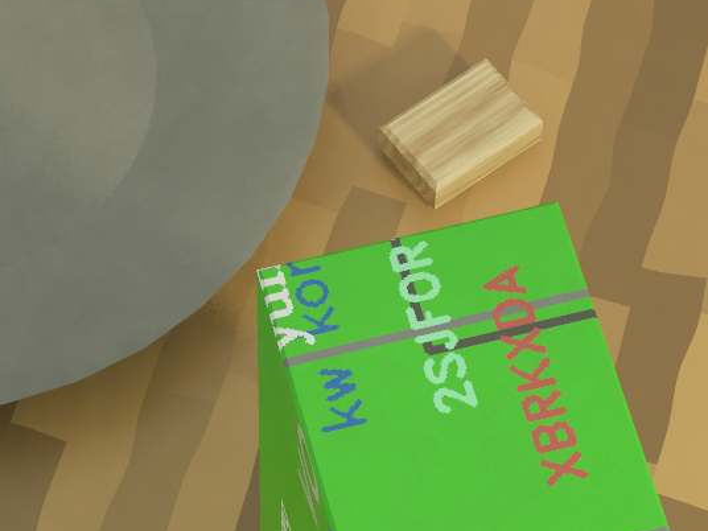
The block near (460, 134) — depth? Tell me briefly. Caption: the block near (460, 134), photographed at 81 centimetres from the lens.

According to the information above, 81 centimetres.

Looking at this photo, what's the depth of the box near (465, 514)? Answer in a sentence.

That's 59.6 centimetres.

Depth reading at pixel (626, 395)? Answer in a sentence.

The camera is 79.1 centimetres from pixel (626, 395).

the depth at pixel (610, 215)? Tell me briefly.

81.4 centimetres.

